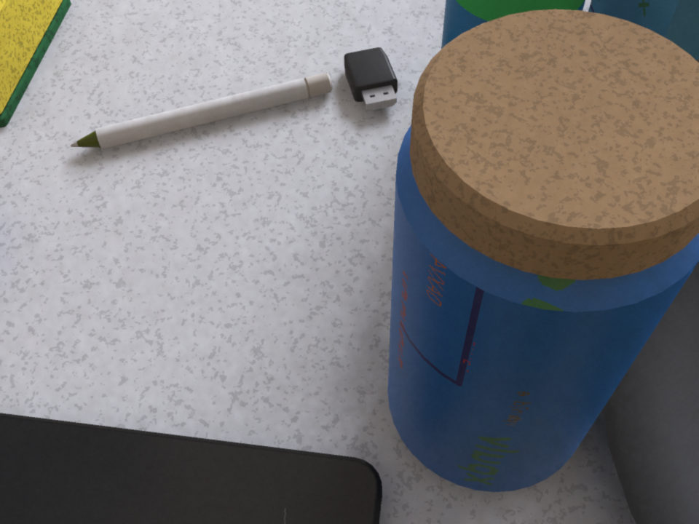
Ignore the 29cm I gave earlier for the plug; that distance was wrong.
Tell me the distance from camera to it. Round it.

Approx. 33cm.

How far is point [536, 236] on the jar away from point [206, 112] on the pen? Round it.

Approx. 23cm.

